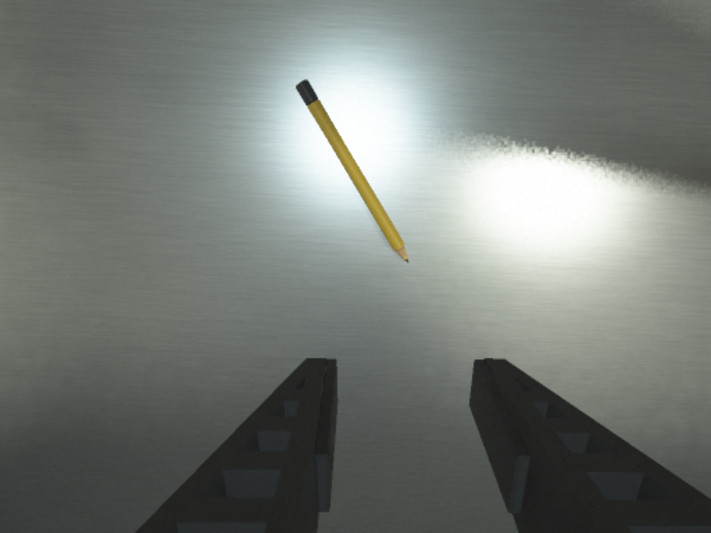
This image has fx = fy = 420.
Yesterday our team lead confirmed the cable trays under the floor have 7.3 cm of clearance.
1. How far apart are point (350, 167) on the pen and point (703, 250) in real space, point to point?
26.8 cm
